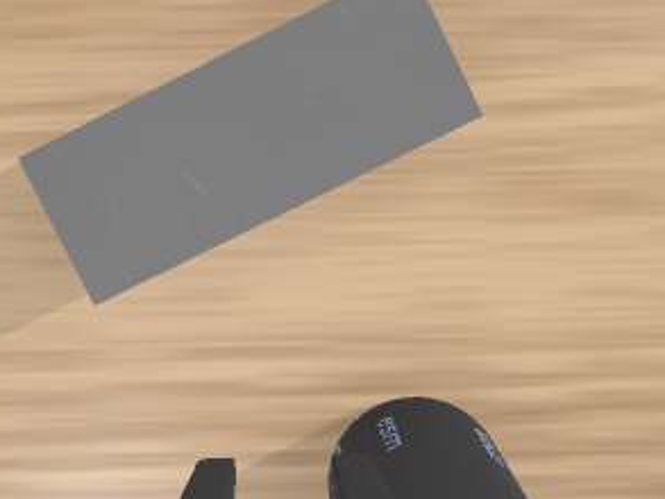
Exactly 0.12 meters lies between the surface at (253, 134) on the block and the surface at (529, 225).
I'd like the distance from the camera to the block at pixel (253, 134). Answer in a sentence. The depth is 0.229 meters.
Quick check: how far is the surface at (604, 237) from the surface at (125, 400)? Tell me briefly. Straight line: 0.203 meters.
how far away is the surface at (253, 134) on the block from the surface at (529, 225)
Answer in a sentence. I get 0.12 meters.
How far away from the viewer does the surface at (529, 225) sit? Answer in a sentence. The camera is 0.281 meters from the surface at (529, 225).
